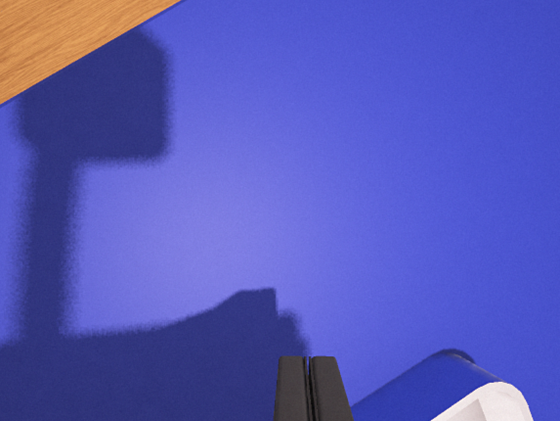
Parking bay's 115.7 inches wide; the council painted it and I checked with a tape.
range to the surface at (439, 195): 8.1 inches
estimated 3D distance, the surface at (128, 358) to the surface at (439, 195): 6.8 inches
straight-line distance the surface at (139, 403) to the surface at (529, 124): 9.8 inches
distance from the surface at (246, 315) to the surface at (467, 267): 4.9 inches
